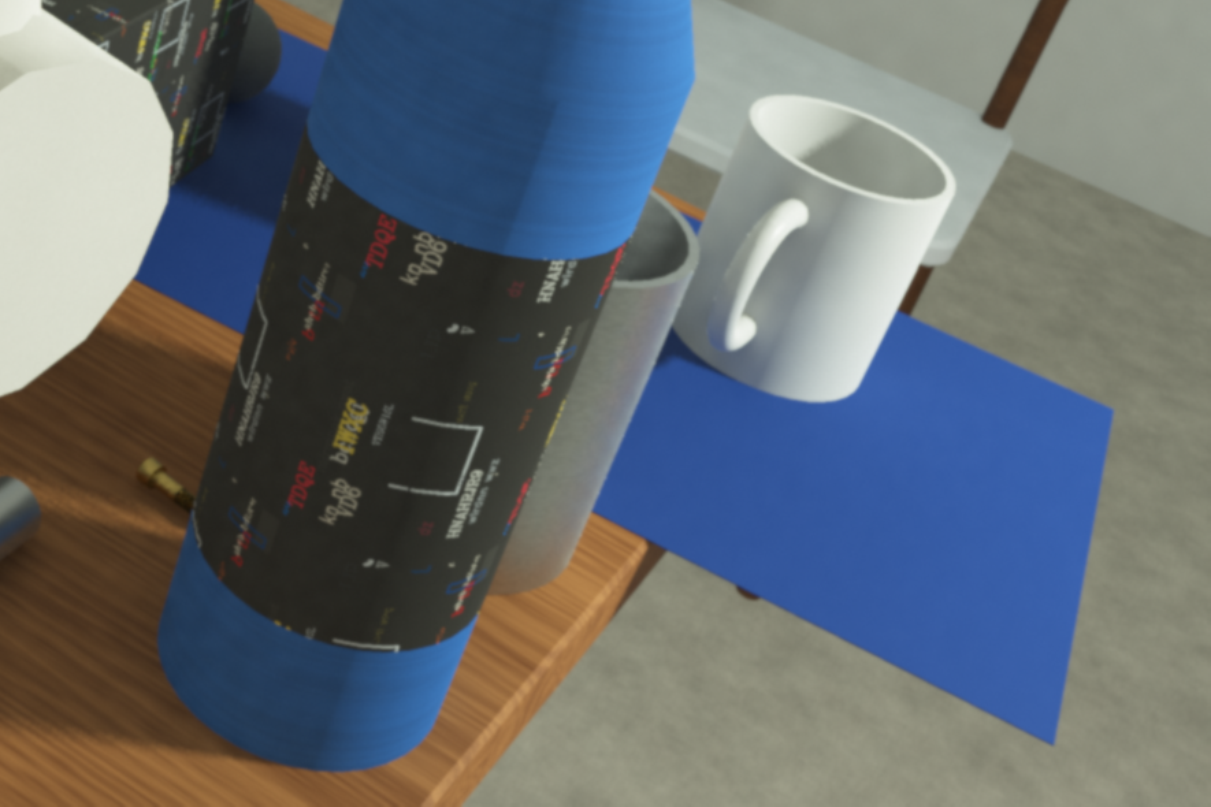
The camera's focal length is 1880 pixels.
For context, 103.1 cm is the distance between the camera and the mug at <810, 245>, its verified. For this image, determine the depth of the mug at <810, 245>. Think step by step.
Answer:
Distance from the camera = 103.1 cm (as stated)
There's nothing to calculate: the depth is 103.1 cm.
